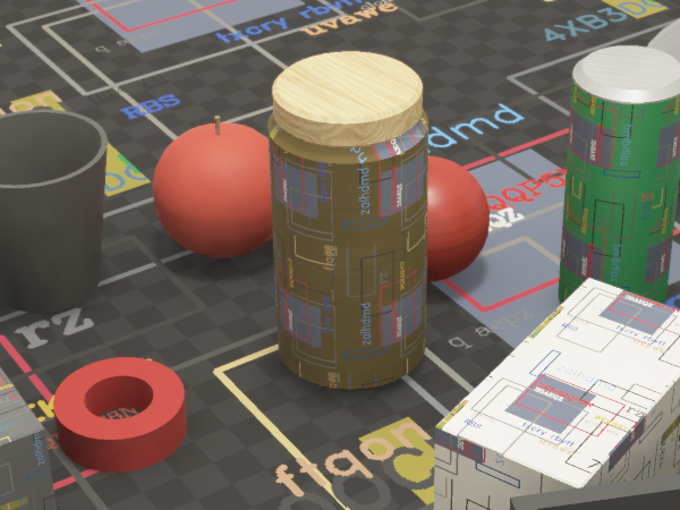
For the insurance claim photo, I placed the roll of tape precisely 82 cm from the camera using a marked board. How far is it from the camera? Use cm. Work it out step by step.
Distance ≈ 82.0 cm (from the question)
So the depth is 82.0 cm.
